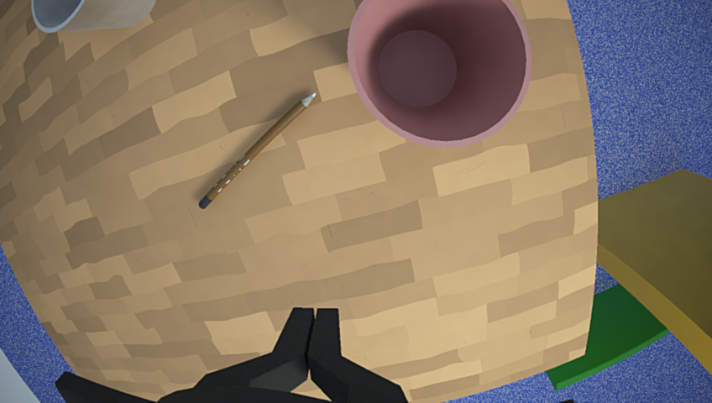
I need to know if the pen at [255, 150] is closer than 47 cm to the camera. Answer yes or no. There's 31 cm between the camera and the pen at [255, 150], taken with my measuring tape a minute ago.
Yes

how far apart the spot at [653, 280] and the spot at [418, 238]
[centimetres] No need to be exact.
Straight line: 124 cm.

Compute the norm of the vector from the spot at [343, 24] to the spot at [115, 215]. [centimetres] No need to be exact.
I get 36 cm.

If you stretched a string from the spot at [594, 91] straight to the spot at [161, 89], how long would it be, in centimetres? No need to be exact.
I get 196 cm.

